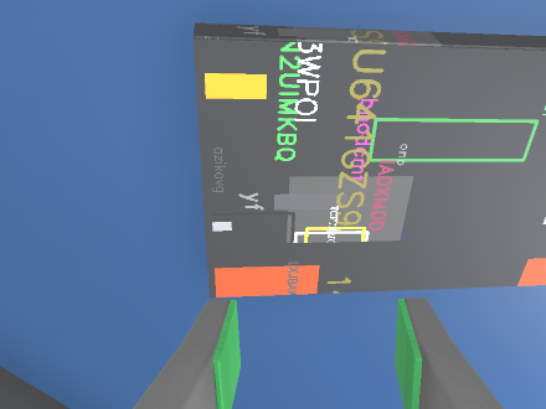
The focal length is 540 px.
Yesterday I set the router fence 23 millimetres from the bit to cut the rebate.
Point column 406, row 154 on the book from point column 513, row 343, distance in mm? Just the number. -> 219
